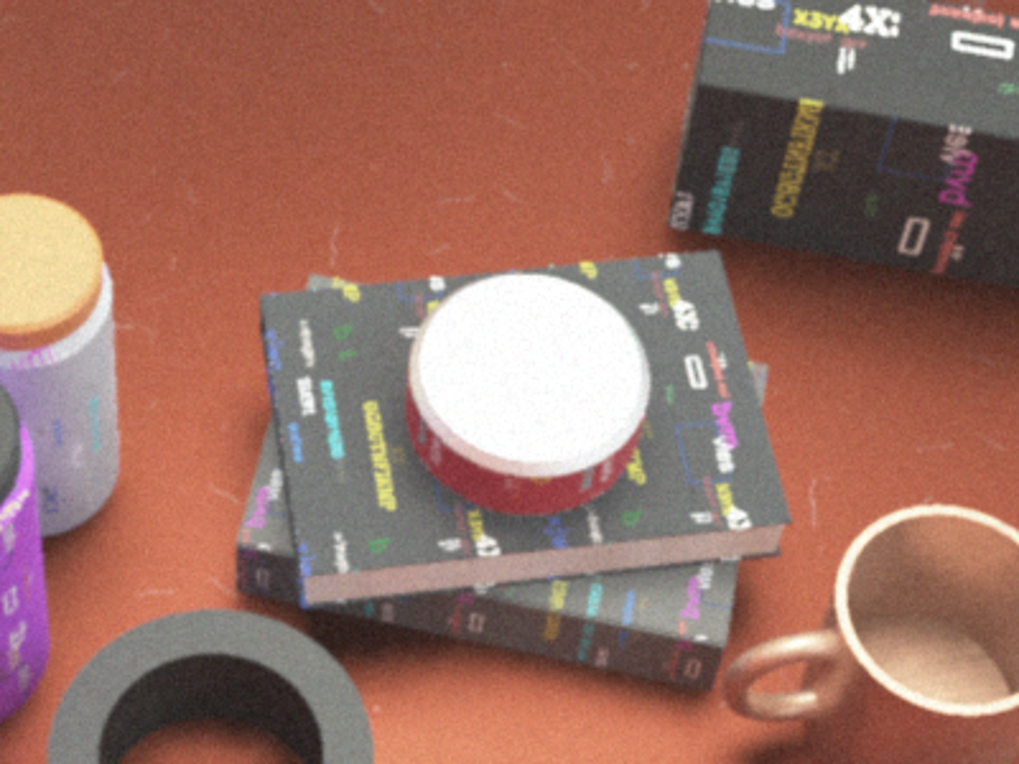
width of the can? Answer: approximately 84 millimetres
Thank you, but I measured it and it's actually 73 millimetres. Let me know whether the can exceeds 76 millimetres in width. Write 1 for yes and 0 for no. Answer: 0
